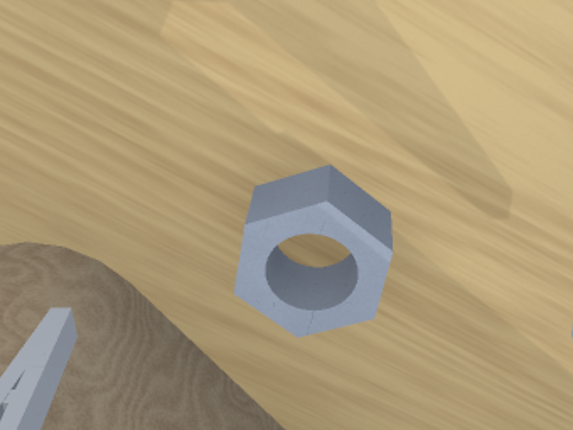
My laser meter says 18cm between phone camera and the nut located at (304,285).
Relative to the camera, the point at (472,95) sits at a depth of 16.1cm.
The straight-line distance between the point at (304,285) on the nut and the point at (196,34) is 6.1cm.
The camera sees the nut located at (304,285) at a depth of 18cm.
